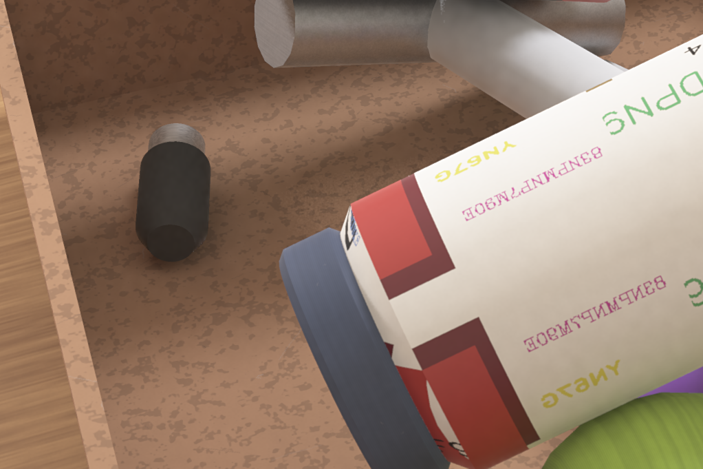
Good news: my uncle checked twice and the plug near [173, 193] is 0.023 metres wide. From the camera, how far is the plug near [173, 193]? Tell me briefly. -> Seen from the camera, the plug near [173, 193] lies at a depth of 0.874 metres.
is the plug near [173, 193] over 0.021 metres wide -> yes
